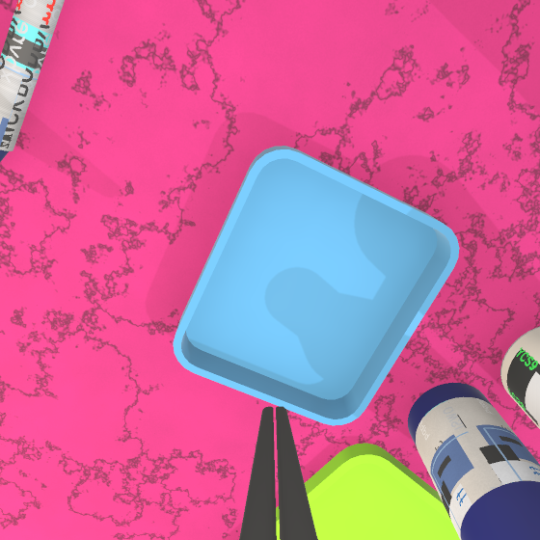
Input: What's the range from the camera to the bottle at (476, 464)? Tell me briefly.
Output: The bottle at (476, 464) sits about 22.3 cm away.
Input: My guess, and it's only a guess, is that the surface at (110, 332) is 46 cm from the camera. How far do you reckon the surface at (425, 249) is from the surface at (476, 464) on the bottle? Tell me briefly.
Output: Looks like 10.7 cm.
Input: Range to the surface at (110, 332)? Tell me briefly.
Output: Estimated at 26.4 cm.
